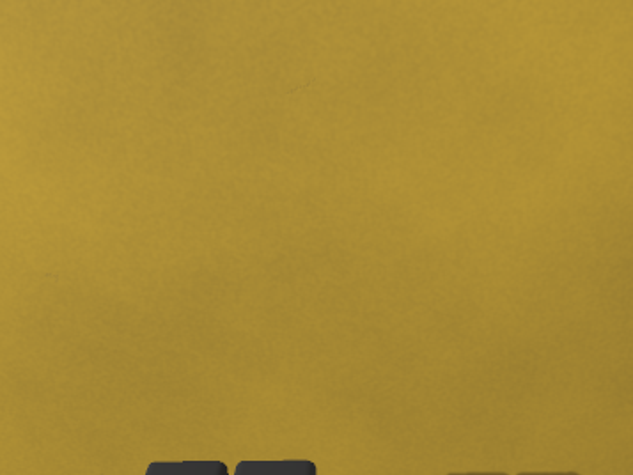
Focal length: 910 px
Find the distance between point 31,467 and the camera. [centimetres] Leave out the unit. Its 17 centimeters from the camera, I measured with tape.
17
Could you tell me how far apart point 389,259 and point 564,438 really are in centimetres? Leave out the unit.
5
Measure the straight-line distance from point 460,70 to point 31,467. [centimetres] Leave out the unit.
11
